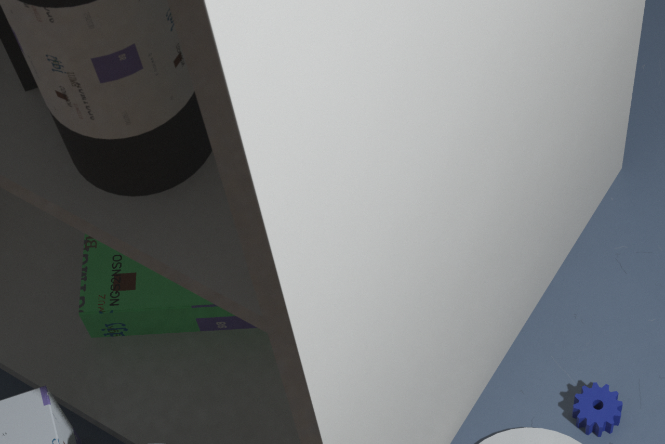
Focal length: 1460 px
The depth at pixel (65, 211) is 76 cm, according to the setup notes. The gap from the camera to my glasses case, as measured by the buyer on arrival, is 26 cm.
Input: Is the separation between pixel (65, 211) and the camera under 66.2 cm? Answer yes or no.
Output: no
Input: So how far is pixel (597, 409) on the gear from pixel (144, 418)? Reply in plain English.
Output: Straight line: 35 cm.
